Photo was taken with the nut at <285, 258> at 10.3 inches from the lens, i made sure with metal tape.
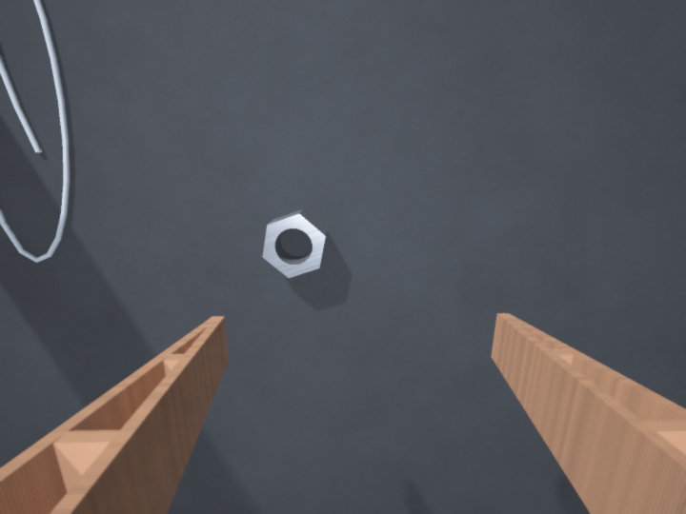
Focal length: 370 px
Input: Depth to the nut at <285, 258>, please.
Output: 10.3 inches
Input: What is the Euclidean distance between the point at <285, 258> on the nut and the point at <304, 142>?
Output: 3.2 inches
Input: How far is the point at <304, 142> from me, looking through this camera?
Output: 10 inches
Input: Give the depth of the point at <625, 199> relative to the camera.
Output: 10.3 inches
